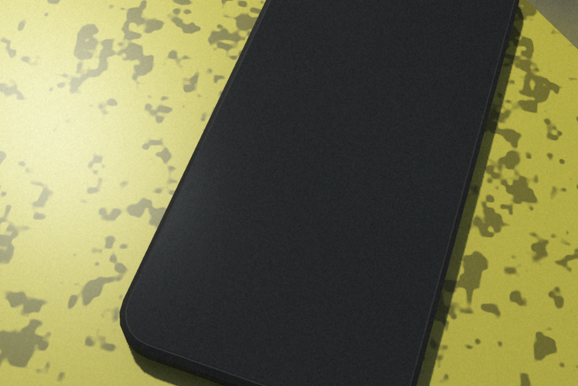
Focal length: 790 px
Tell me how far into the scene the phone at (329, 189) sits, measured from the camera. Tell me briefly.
Relative to the camera, the phone at (329, 189) sits at a depth of 21.2 centimetres.

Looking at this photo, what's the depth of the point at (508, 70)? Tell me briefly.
Seen from the camera, the point at (508, 70) lies at a depth of 24.5 centimetres.

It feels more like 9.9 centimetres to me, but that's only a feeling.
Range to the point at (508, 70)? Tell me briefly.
The depth of the point at (508, 70) is 24.5 centimetres.

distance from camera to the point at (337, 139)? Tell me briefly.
In camera coordinates, the point at (337, 139) has a depth of 22 centimetres.

